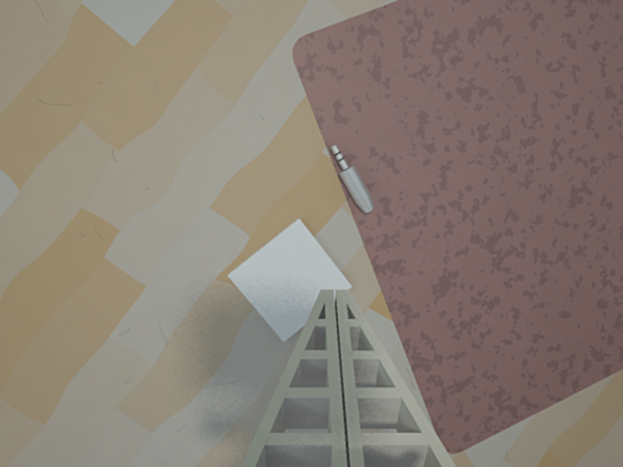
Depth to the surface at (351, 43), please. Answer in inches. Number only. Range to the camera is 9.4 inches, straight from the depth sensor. 9.4
